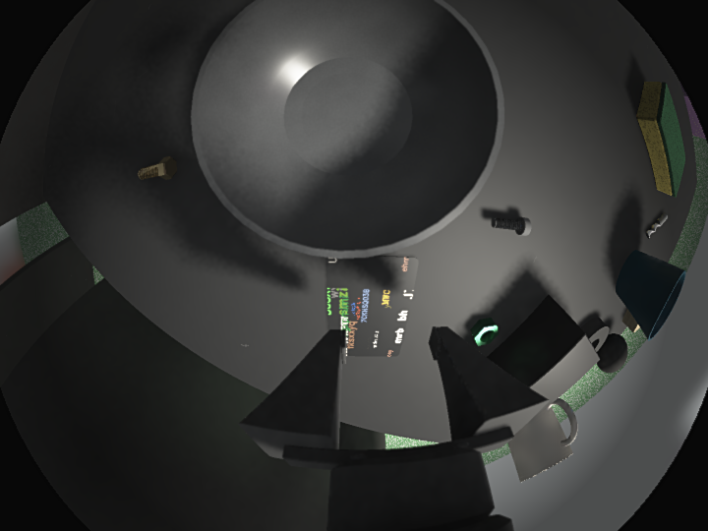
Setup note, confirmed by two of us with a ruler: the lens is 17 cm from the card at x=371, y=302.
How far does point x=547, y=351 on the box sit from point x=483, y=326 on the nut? About 6.8 cm
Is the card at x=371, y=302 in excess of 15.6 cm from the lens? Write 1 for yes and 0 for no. 1
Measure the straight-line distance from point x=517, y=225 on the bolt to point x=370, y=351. About 15.6 cm
